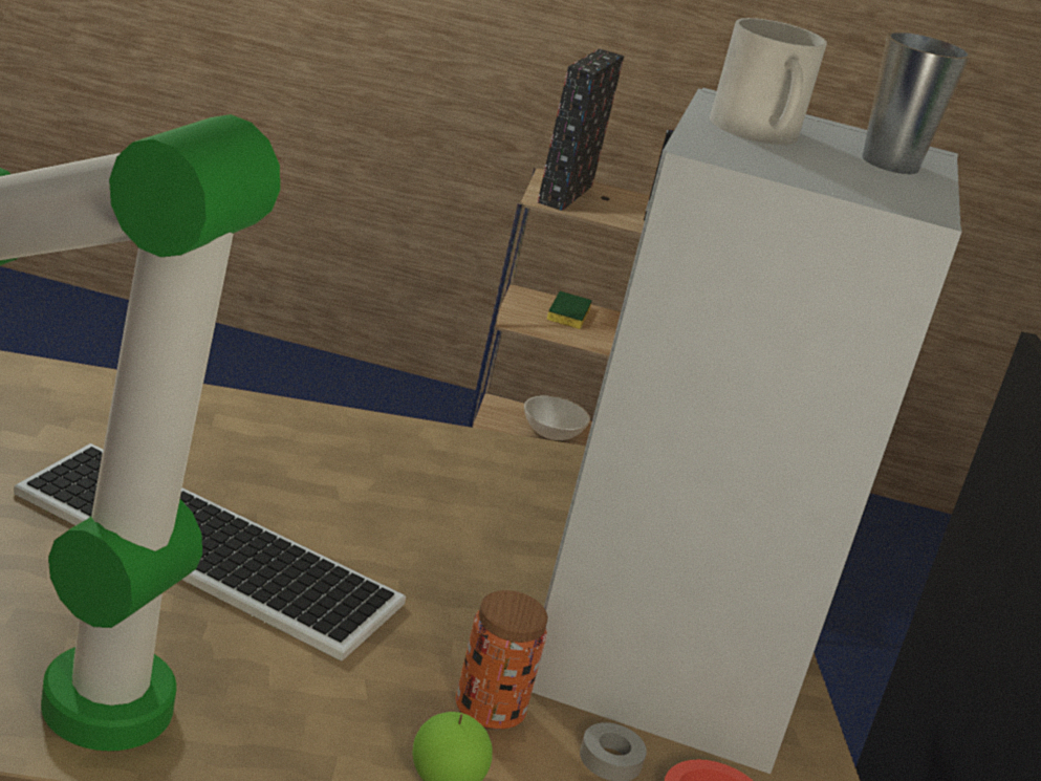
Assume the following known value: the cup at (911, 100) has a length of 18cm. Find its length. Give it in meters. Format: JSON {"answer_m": 0.18}
